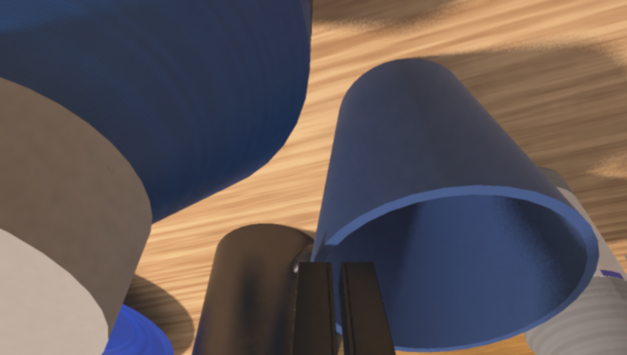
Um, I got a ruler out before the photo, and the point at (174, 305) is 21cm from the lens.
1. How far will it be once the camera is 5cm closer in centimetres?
16cm
